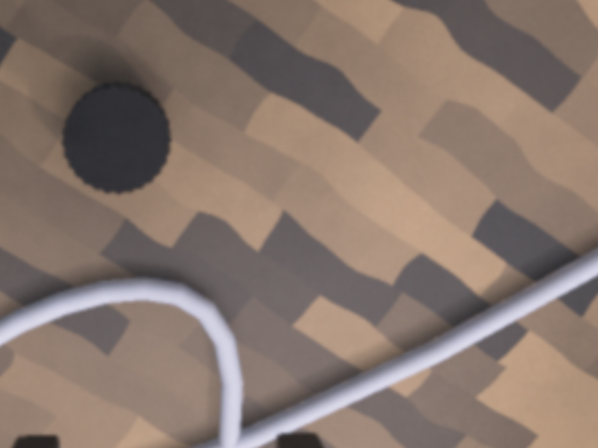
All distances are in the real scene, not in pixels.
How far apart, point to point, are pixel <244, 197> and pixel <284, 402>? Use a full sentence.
The Euclidean distance from pixel <244, 197> to pixel <284, 402> measures 2.8in.
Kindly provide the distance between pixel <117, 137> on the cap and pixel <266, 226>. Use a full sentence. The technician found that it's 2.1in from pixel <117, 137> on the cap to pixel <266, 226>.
The vector from pixel <117, 137> on the cap to pixel <266, 226> has a length of 2.1in.
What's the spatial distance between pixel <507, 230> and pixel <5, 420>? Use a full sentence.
The 3D distance between pixel <507, 230> and pixel <5, 420> comes to 6.5in.
